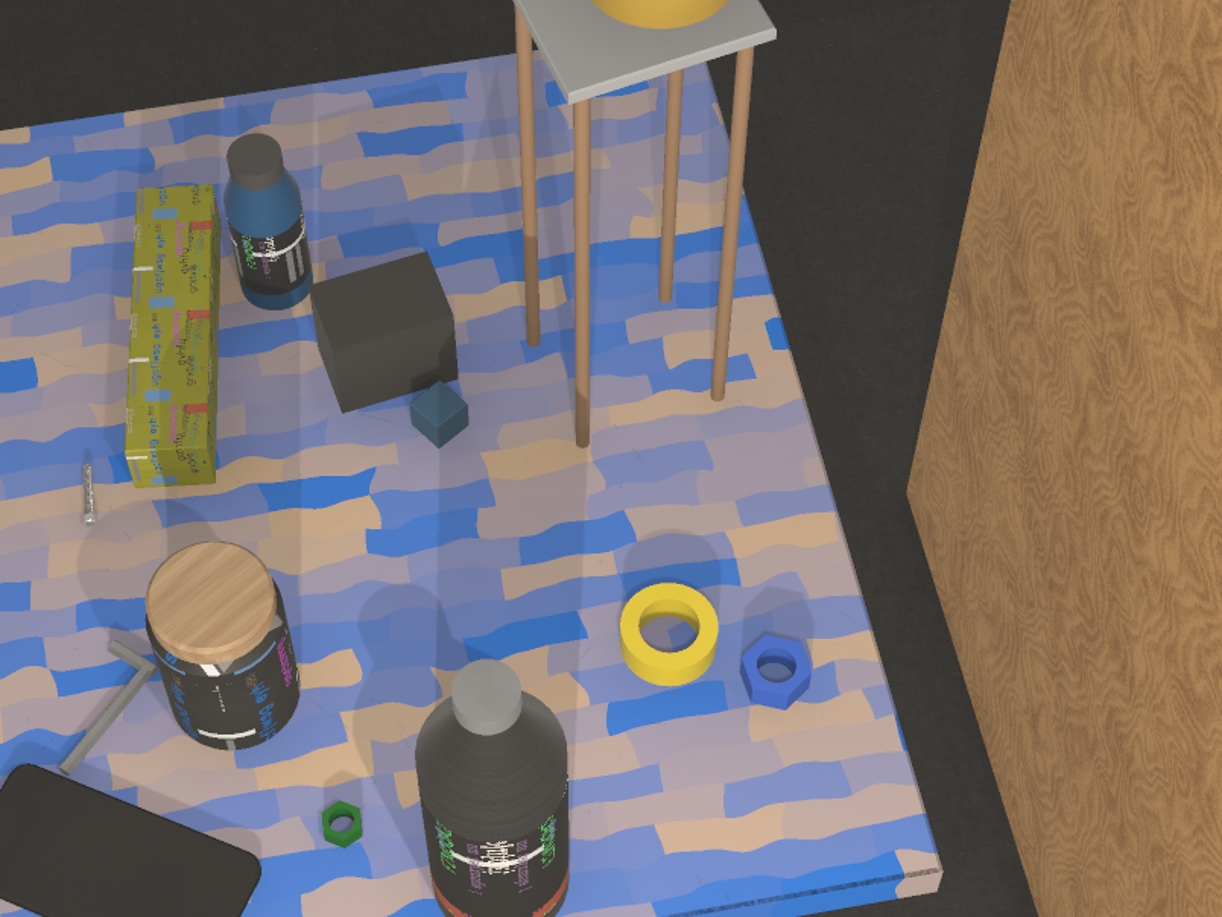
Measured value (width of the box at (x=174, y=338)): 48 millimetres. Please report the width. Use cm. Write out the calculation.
True span = 4.8 cm (given)
So the width is 4.8 cm.
